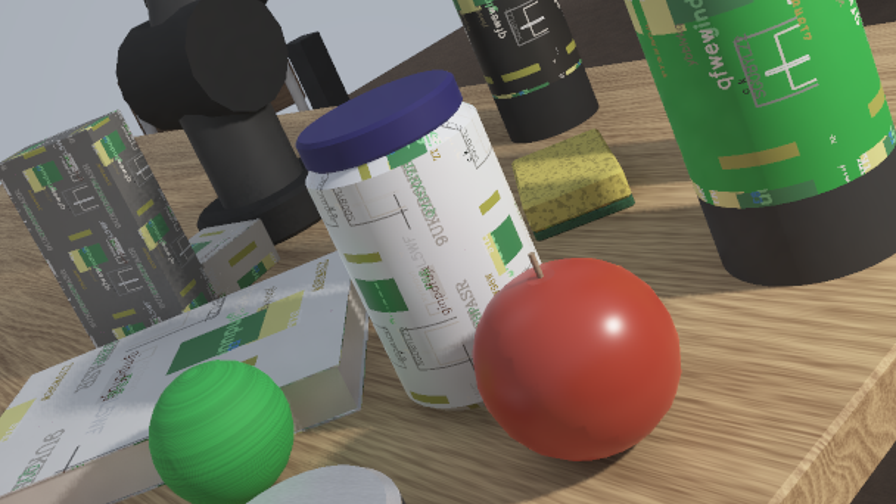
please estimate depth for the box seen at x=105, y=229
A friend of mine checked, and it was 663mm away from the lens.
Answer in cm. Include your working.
Depth = 66.3 cm (given)
No estimate is needed, so the answer is 66.3 cm.
